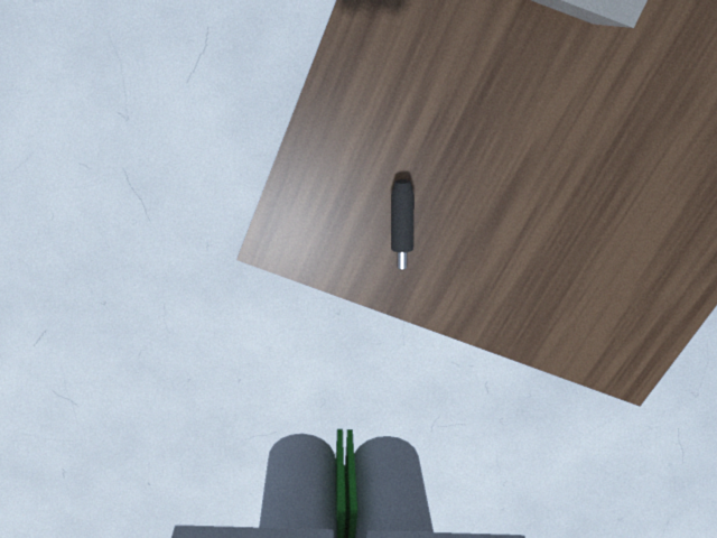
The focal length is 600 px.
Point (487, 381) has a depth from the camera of 0.356 m.
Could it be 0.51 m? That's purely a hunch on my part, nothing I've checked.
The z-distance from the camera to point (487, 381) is 0.356 m.
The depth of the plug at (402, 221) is 0.297 m.
